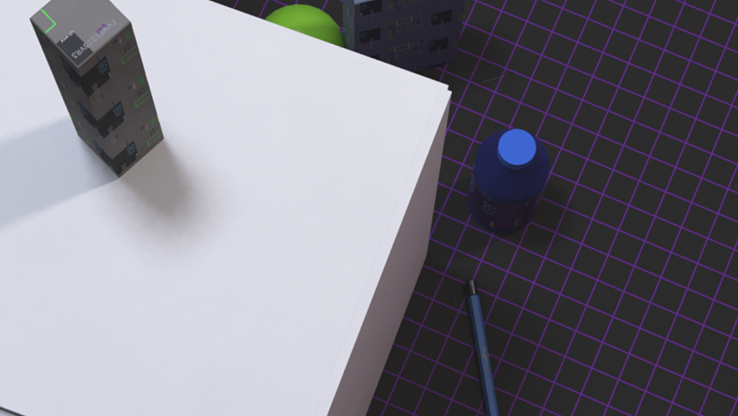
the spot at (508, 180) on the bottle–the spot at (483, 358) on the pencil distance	17 centimetres
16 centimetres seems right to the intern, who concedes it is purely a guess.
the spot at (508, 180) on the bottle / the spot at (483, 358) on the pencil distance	17 centimetres
